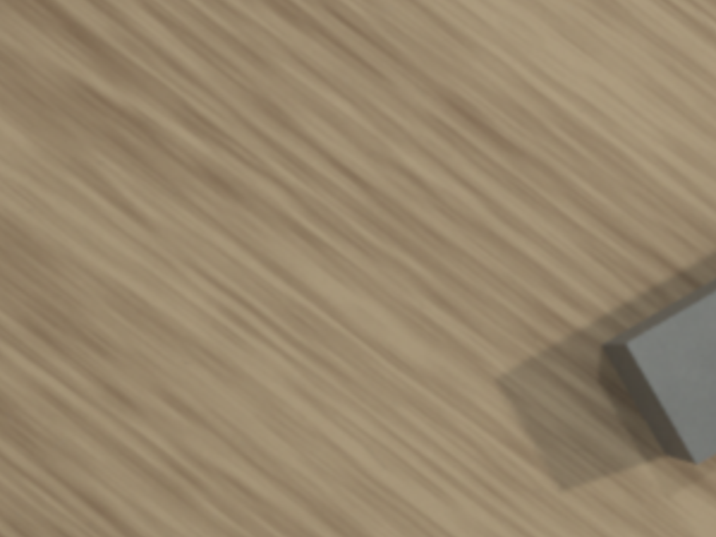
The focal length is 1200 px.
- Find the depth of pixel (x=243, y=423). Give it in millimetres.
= 335
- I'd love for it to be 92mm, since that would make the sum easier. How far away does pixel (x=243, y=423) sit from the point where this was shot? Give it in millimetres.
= 335
